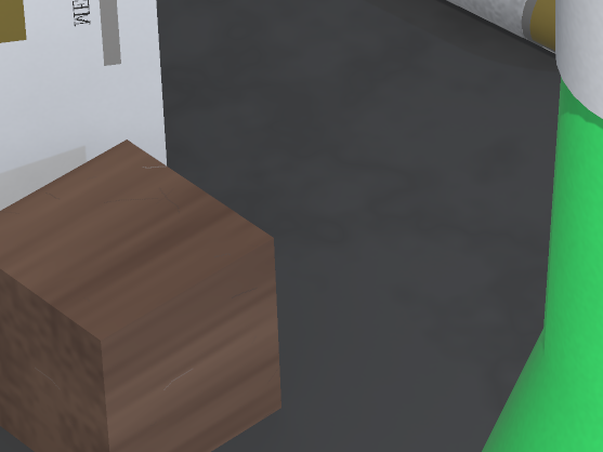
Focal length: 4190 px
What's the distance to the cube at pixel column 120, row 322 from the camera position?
647 mm
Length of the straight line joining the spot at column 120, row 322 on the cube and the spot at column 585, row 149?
257 mm
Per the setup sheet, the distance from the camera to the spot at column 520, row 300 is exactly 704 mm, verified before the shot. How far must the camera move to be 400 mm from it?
304 mm
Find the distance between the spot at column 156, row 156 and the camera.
691 mm
